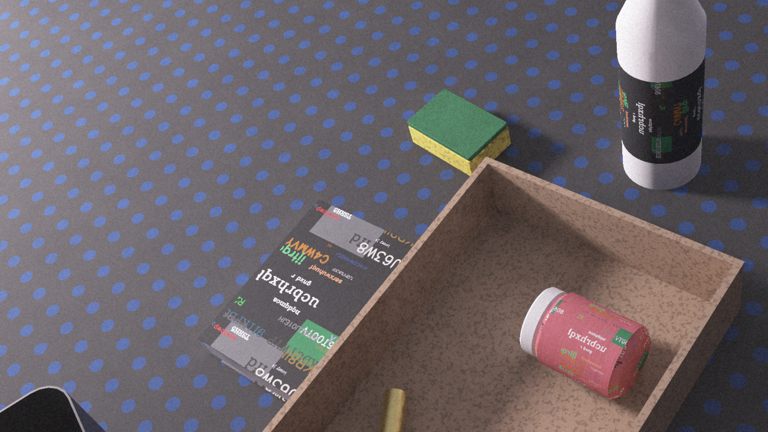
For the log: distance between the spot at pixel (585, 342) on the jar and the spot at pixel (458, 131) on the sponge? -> about 30.8 cm
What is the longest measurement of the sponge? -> about 10 cm
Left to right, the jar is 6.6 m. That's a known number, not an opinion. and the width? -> Roughly 6.6 cm. The 6.6 m figure must have the wrong number or unit.
